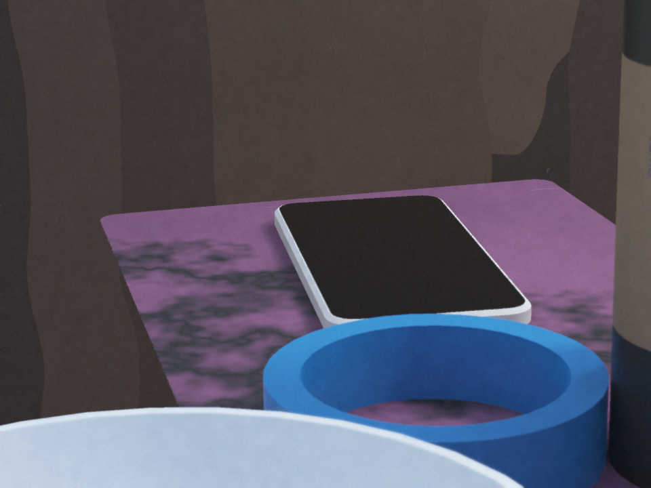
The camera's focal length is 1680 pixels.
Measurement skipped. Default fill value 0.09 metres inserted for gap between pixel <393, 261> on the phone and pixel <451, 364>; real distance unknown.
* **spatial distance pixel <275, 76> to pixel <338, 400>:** 0.35 metres
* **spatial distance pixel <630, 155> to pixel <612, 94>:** 0.44 metres
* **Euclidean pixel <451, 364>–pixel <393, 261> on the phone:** 0.11 metres
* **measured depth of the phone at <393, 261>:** 0.62 metres
